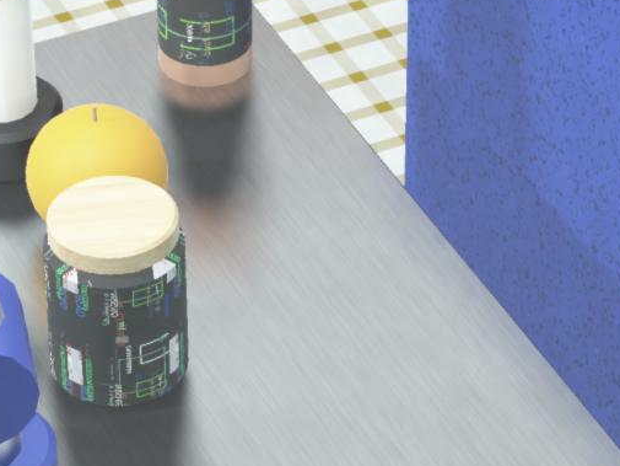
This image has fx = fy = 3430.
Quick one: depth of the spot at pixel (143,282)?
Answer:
1.78m
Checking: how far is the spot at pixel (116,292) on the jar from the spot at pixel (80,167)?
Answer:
0.14m
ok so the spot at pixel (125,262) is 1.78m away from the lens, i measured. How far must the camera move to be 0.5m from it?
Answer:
1.28m
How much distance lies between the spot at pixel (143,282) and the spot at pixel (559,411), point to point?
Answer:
0.24m
